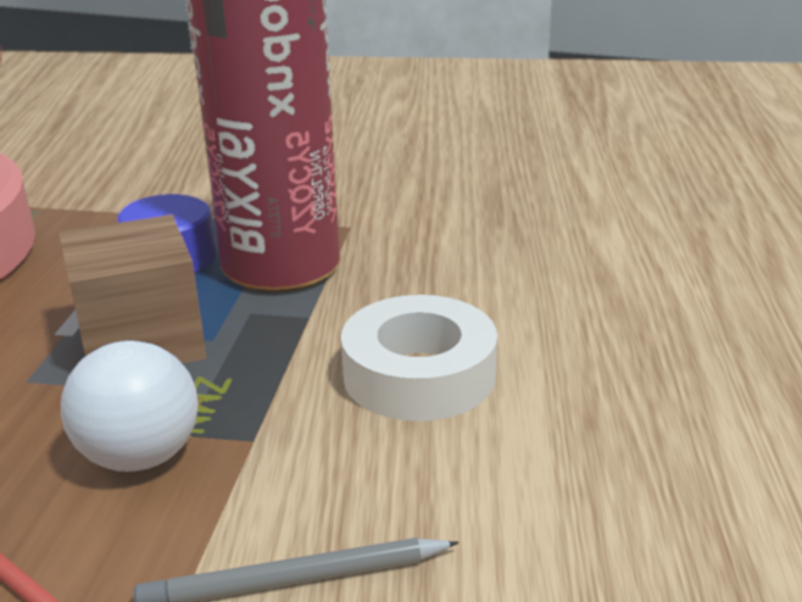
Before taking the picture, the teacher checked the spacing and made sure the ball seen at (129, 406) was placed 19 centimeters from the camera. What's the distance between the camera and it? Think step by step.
Depth = 19.0 cm, as given
No estimate is needed, so the answer is 19.0 cm.
